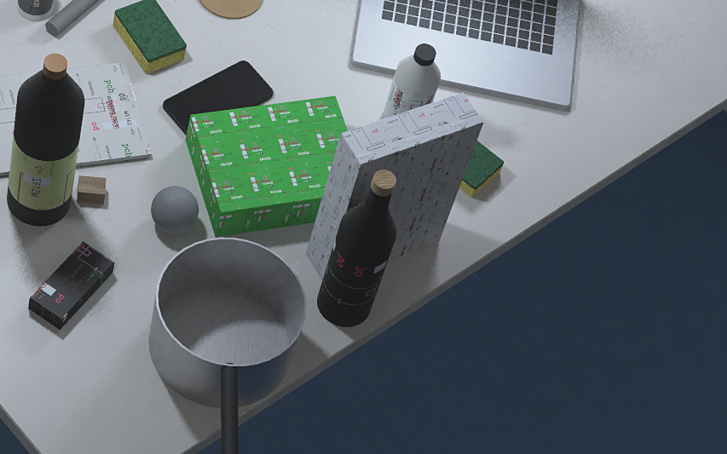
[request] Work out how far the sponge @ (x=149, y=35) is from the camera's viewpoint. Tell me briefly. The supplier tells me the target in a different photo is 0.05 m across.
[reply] 3.47 m or so.
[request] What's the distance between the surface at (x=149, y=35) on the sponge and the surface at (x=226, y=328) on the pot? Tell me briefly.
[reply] Somewhere around 0.48 m.
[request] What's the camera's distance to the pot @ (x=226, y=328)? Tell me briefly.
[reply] It's roughly 3.25 m from the lens.
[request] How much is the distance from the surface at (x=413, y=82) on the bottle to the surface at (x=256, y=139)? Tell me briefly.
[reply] Somewhere around 0.24 m.
